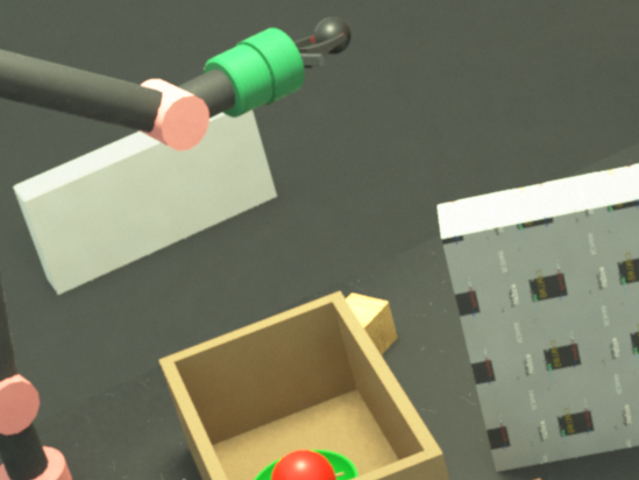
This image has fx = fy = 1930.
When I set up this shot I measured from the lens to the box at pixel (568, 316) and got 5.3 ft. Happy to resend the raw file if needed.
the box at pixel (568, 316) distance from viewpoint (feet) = 5.3
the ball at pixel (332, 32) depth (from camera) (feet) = 6.1
